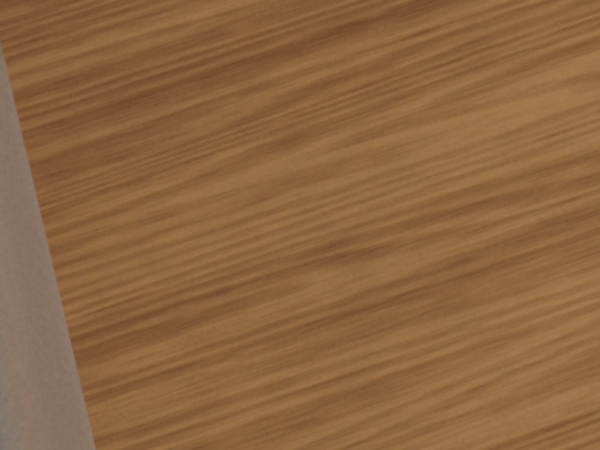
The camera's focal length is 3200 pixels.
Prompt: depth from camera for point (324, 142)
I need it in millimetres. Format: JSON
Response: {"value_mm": 808}

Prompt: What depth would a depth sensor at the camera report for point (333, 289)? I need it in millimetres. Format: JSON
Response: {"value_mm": 766}

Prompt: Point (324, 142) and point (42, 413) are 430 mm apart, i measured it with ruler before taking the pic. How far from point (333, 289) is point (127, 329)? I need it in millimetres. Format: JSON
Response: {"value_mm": 50}

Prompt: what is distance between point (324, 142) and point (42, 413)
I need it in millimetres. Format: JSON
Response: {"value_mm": 430}

